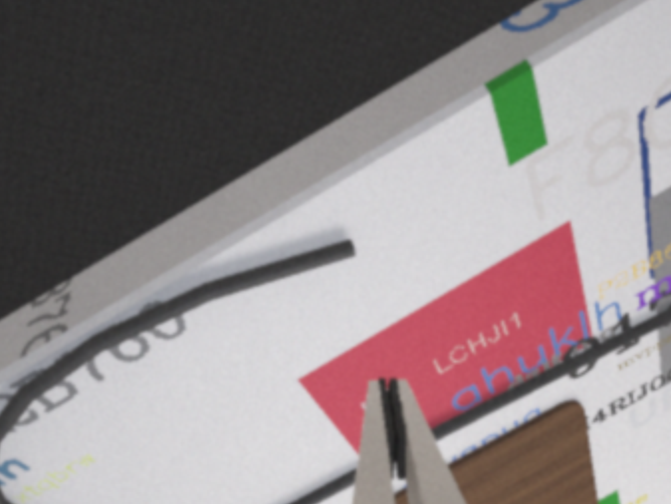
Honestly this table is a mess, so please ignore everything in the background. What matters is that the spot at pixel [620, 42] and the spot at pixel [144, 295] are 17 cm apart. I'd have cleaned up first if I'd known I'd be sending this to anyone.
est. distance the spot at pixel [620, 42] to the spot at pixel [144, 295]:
17 cm.
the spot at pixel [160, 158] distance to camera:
95.7 cm.
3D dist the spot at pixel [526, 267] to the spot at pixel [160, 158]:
84.6 cm.
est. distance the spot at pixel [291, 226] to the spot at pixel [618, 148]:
12.2 cm.
